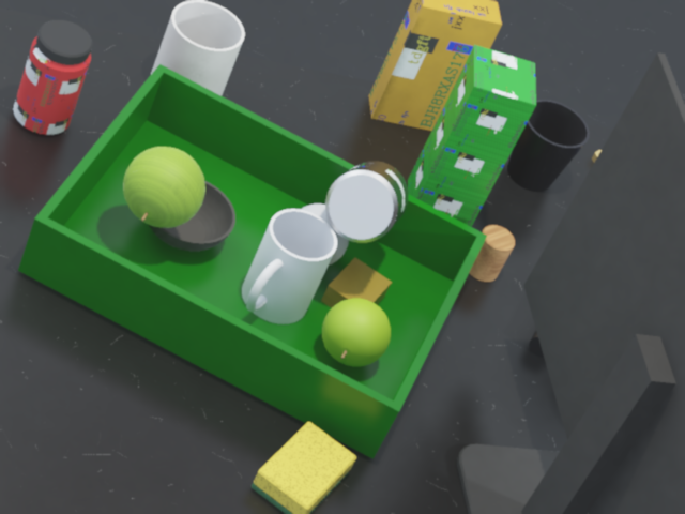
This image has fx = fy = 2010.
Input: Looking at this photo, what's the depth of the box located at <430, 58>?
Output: about 7.5 ft
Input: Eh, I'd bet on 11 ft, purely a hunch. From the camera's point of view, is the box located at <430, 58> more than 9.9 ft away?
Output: no
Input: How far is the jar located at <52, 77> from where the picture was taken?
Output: about 6.8 ft
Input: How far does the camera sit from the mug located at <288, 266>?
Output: about 6.6 ft
